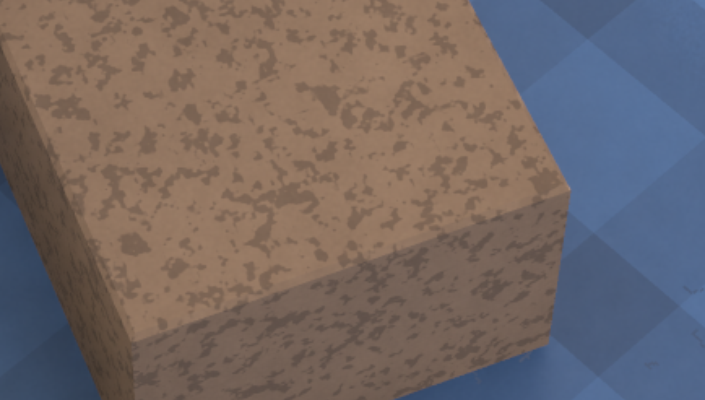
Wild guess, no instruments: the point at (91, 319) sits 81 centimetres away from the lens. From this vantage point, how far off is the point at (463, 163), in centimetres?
roughly 44 centimetres
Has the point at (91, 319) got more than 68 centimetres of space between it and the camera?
no
